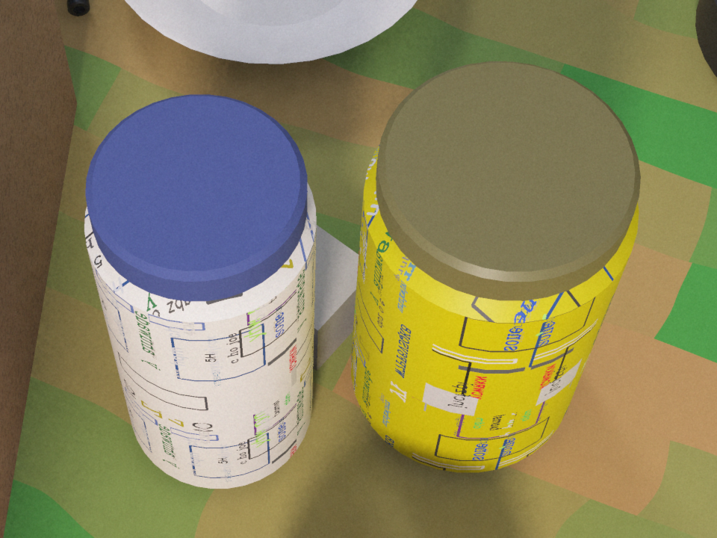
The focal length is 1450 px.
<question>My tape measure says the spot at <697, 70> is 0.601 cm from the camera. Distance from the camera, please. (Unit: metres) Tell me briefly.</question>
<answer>That 0.601 cm doesn't fit this picture. I'd estimate 0.601 meters.</answer>
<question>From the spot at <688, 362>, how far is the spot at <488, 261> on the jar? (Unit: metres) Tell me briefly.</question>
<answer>It comes to 0.172 meters.</answer>
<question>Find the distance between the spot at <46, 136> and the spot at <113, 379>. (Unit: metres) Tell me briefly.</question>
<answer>Estimated: 0.092 meters.</answer>
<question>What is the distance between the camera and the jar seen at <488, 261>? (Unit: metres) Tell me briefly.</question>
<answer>The camera is 0.391 meters from the jar seen at <488, 261>.</answer>
